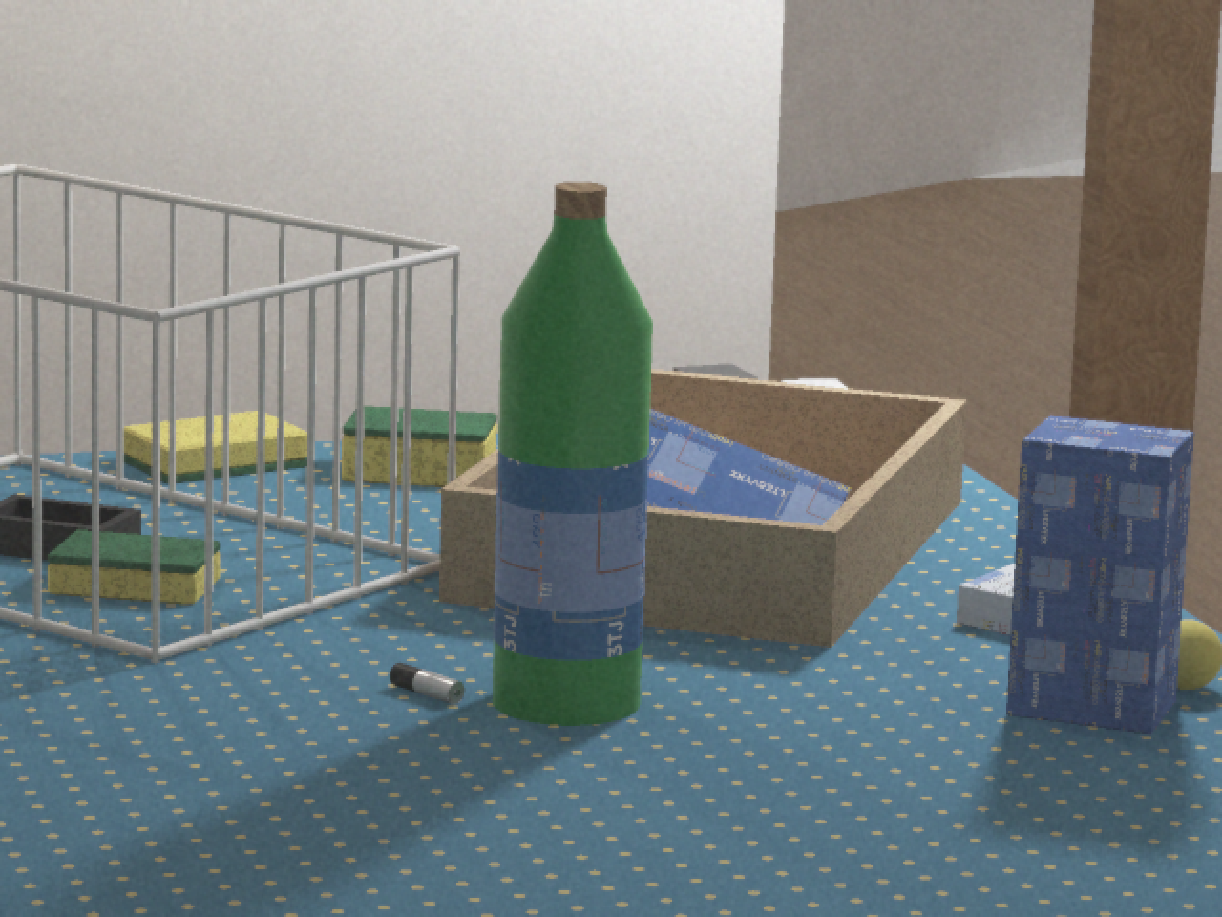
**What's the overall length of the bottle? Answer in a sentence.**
The longest visible dimension of the bottle is 0.32 meters.

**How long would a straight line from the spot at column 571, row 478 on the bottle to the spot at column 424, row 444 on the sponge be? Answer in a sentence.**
Between the spot at column 571, row 478 on the bottle and the spot at column 424, row 444 on the sponge, the distance is 0.56 meters.

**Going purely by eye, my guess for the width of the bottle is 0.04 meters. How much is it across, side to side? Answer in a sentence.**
Measured across, the bottle comes to 0.09 meters.

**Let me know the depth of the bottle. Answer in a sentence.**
The camera sees the bottle at a depth of 2.32 meters.

